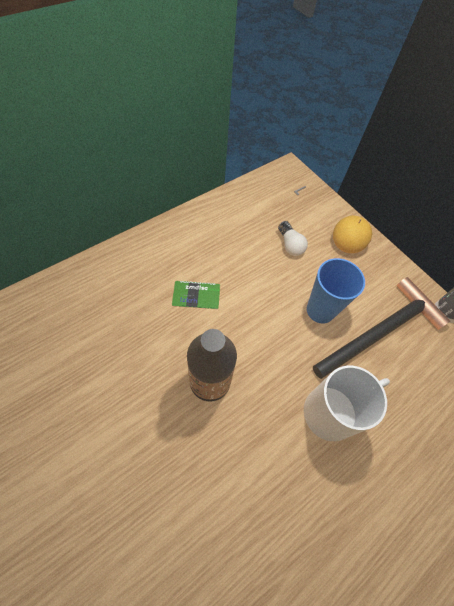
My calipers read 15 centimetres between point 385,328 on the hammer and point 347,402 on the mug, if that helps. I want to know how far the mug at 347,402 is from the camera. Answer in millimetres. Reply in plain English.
582 mm from the camera.
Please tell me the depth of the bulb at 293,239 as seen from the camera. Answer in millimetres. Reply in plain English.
Depth: 686 mm.
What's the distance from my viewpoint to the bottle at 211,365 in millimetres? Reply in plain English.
The camera is 453 mm from the bottle at 211,365.
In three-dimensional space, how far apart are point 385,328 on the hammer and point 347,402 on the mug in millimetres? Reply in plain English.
150 mm, going by the figure you gave.
